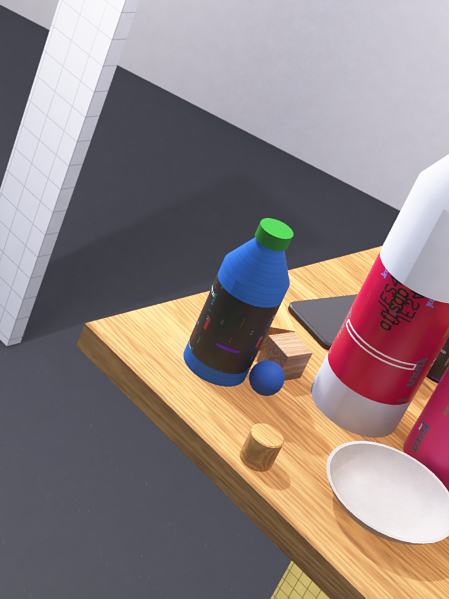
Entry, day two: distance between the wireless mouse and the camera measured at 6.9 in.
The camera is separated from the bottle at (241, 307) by 42 in.
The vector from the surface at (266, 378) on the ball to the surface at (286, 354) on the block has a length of 1.6 in.
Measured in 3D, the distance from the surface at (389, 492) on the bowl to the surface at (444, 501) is 1.8 in.
